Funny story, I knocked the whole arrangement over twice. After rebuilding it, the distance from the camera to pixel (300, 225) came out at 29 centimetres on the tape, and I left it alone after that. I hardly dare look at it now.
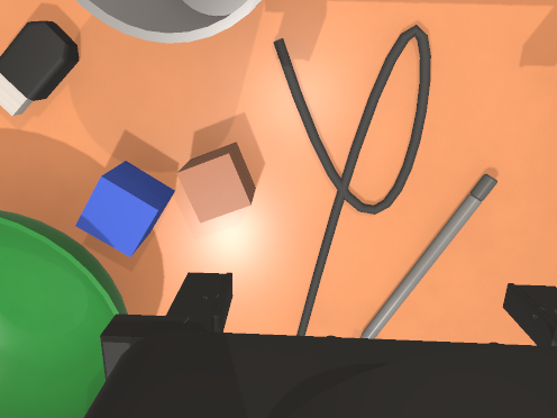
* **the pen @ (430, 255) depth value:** 28.5 centimetres.
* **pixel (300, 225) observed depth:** 29 centimetres.
